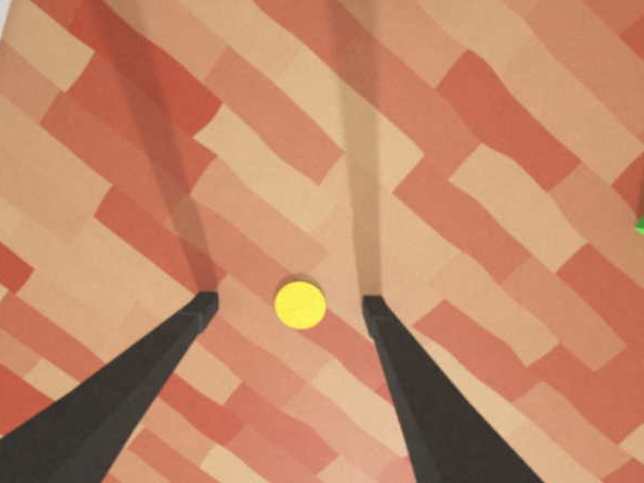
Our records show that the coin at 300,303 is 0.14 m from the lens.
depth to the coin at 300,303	0.14 m
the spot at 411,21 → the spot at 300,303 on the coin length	0.117 m
